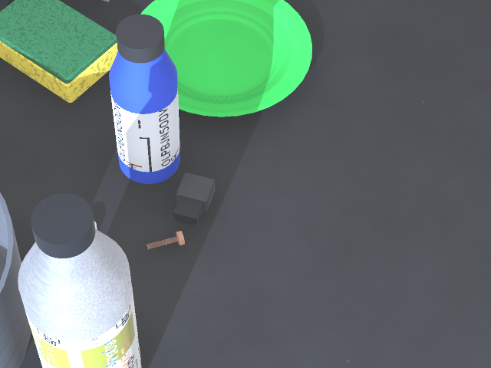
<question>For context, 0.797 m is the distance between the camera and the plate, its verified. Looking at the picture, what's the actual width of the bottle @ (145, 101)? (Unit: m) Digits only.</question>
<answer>0.043</answer>
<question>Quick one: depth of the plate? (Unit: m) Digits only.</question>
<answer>0.797</answer>
